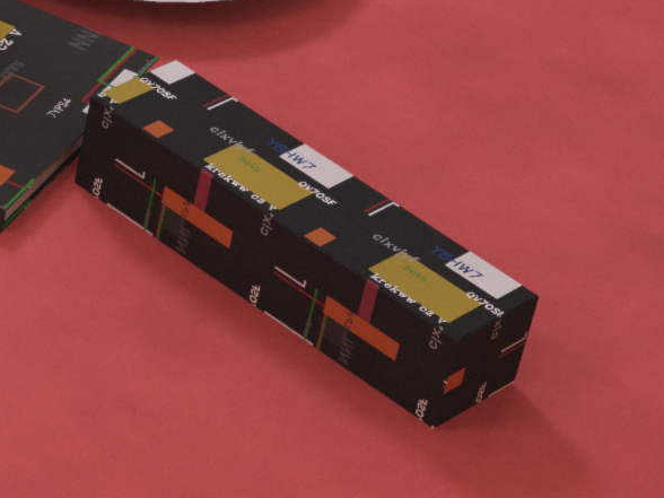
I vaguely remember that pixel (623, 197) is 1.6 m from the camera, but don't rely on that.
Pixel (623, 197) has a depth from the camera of 1.39 m.
